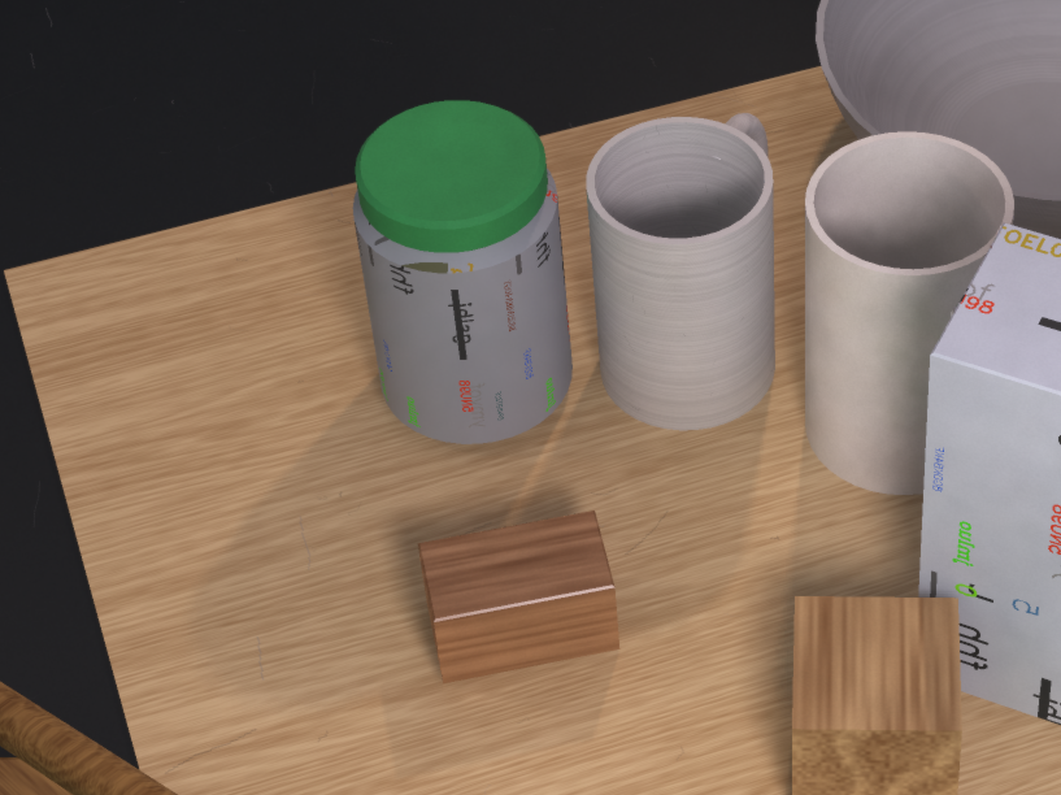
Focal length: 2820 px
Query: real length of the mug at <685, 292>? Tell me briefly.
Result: Roughly 11.5 centimeters at its longest.
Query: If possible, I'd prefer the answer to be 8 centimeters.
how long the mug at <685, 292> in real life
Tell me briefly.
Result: Maybe 11.5 centimeters.
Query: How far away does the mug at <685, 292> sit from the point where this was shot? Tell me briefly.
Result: 99.3 centimeters or so.
